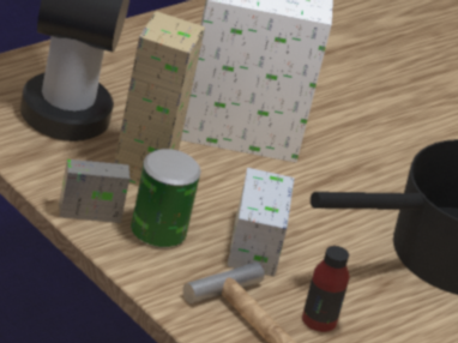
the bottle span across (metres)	0.04
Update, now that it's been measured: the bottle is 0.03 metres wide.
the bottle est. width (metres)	0.03
